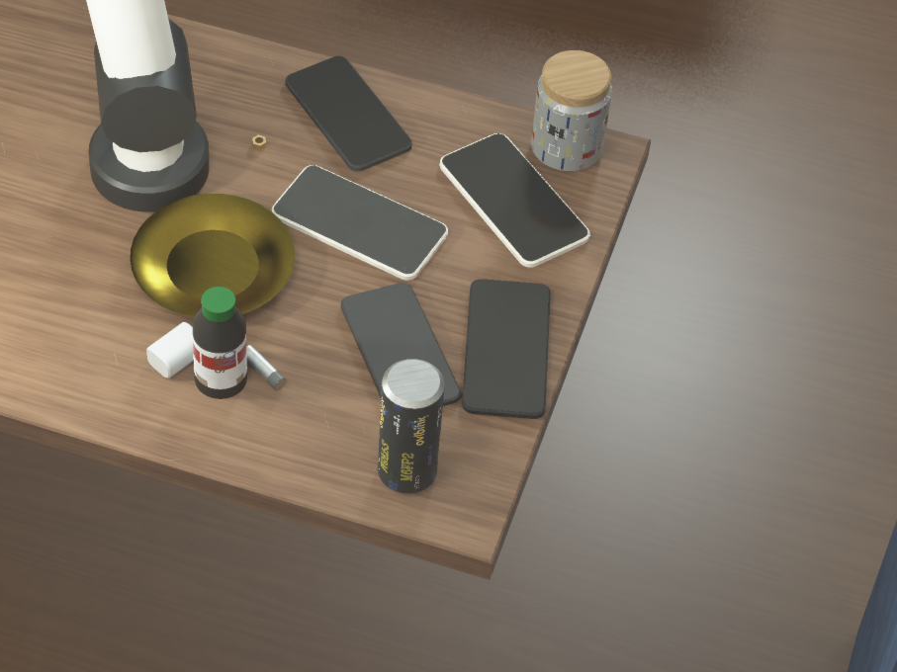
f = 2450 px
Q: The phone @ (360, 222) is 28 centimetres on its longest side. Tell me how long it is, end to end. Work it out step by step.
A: Real size = 28.0 cm, as given
There's nothing to calculate: the length is 28.0 cm.
